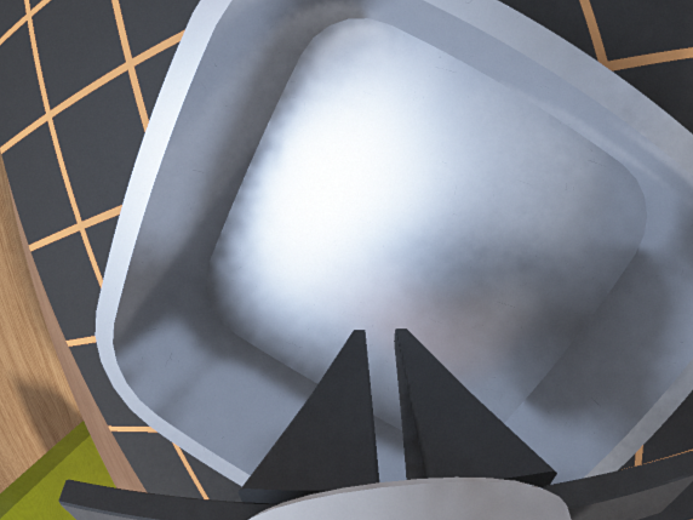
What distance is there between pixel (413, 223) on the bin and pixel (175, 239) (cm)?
7.9cm
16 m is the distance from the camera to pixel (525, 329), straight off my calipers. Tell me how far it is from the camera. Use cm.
16 m can't be right. It looks like about 15.6cm.
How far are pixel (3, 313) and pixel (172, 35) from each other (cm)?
202.4cm
